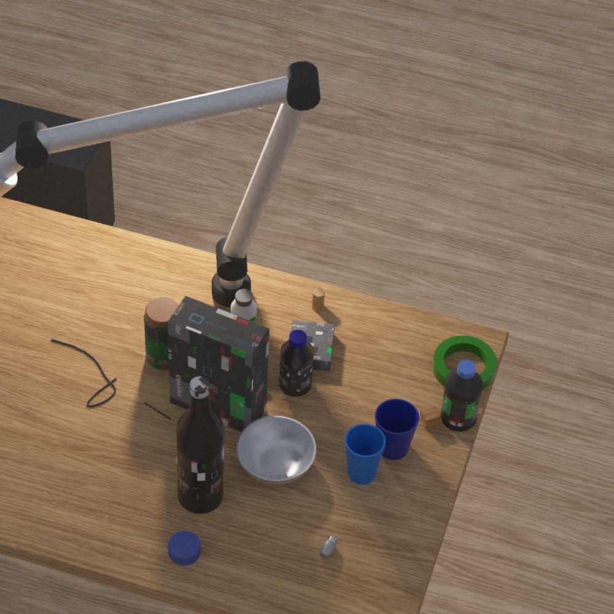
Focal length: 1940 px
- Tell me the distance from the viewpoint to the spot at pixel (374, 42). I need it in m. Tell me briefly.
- The camera is 5.1 metres from the spot at pixel (374, 42).
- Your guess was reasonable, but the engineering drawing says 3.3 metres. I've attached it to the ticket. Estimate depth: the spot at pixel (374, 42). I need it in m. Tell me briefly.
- 3.3 metres.
